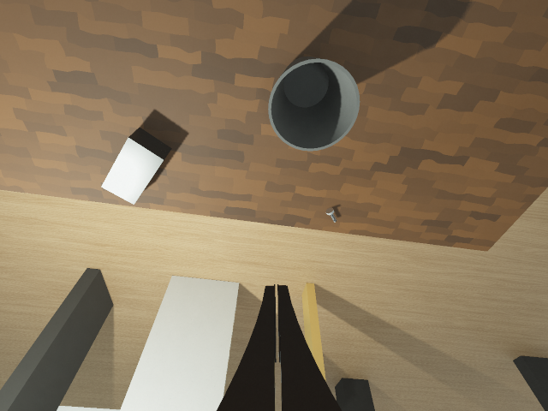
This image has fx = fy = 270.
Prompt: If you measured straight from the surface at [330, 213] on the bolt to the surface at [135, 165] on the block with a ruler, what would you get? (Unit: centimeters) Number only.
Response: 31.7

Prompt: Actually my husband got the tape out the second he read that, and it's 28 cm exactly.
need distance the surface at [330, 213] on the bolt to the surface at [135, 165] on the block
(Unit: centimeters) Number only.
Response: 28

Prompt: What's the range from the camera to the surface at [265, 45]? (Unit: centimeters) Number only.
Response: 28.8

